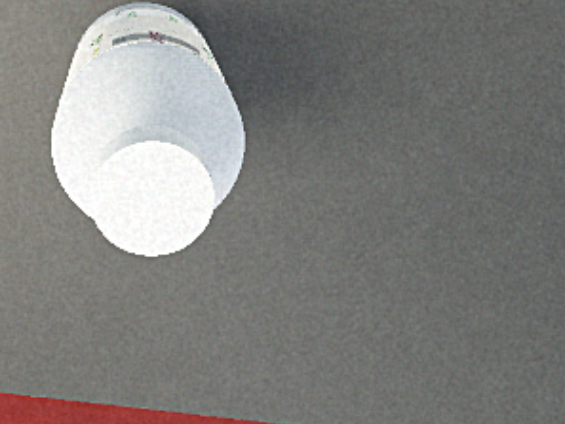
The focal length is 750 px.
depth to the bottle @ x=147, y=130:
182 mm
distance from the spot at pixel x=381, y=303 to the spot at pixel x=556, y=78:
121 mm
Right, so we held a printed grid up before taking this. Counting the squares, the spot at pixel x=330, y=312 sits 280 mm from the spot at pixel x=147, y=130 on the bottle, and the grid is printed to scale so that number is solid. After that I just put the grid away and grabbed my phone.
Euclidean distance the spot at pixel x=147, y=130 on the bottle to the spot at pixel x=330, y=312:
280 mm
